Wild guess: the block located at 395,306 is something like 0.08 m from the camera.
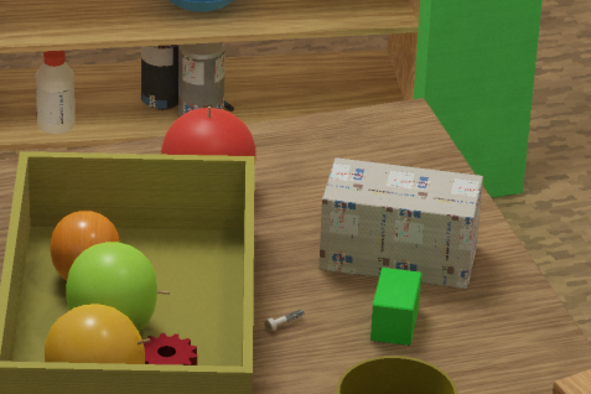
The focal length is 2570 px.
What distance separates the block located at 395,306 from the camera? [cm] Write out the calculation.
Real span ~ 6.2 cm
Endpoints: (390, 343), (400, 270)
Span in pixels = sqrt((400 - 390)**2 + (343 - 270)**2) = 74 px
Distance from the camera = focal length * real span / span in pixels = 2570 * 6.2 / 74 = 215.3 cm
